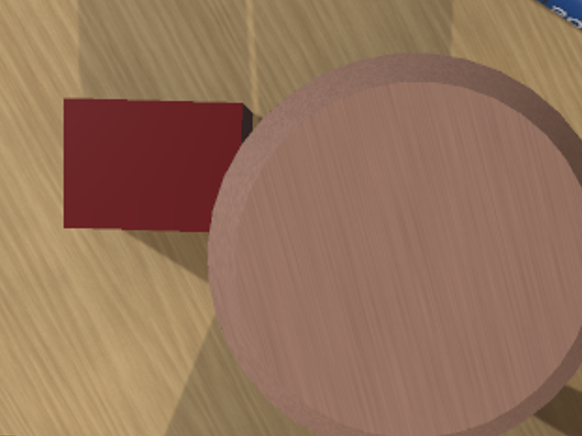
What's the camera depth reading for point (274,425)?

Approximately 0.235 meters

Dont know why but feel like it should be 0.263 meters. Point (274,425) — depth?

Approximately 0.235 meters

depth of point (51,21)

Approximately 0.229 meters

